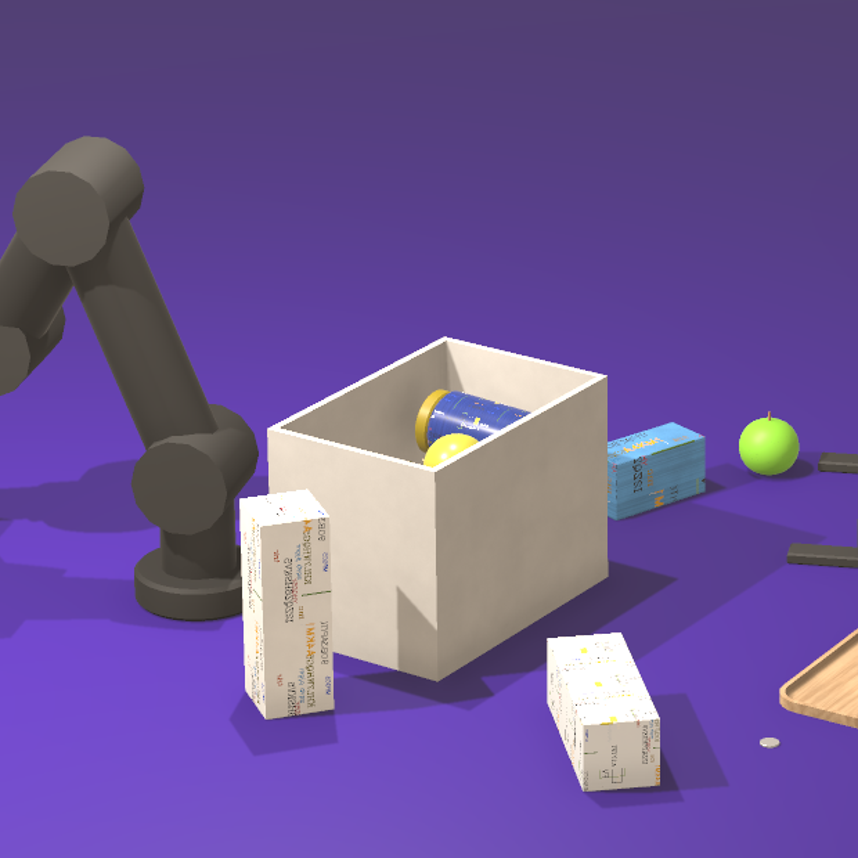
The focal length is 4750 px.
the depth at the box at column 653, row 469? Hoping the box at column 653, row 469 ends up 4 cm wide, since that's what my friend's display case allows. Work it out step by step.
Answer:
Real size ≈ 7.9 cm
Endpoints: (642, 432), (665, 504)
Size in the image = sqrt((665 - 642)^2 + (504 - 432)^2) = 76 px
Distance from the camera = focal length * real size / size in the image = 4750 * 7.9 / 76 = 493.8 cm
